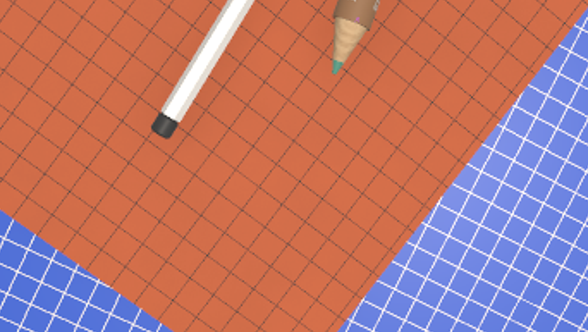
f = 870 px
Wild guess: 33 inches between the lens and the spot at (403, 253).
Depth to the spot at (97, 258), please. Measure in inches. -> 15 inches
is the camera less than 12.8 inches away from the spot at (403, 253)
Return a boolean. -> false
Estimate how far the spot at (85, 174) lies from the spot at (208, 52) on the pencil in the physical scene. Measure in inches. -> 2.9 inches
